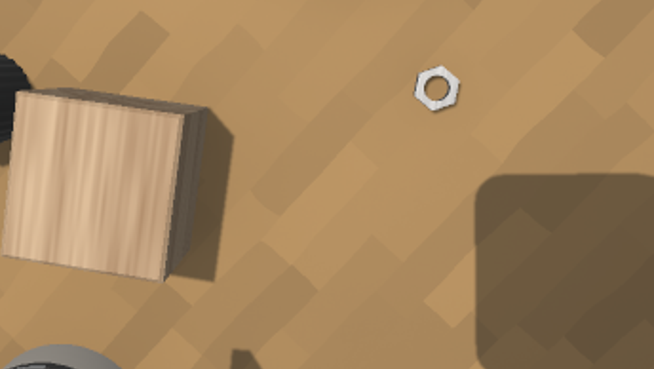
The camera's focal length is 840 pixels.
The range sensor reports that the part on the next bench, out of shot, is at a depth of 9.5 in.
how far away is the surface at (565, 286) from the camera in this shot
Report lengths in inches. 8.7 in.
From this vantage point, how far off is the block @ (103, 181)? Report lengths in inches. 7 in.
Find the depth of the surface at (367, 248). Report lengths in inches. 8.6 in.
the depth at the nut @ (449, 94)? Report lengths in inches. 8.2 in.
